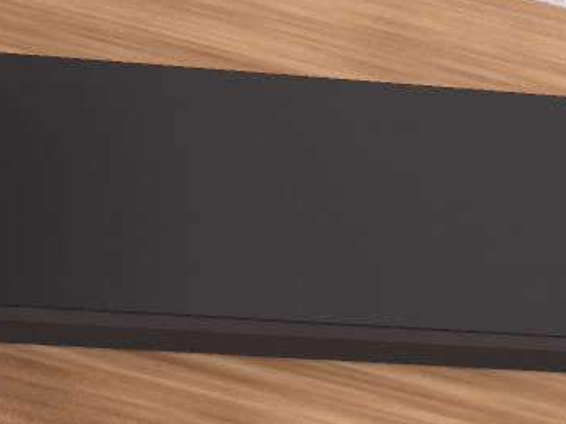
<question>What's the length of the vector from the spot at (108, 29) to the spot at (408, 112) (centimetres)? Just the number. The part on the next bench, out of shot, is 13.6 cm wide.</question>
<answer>5.8</answer>
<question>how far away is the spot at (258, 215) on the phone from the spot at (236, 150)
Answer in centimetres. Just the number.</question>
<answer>1.7</answer>
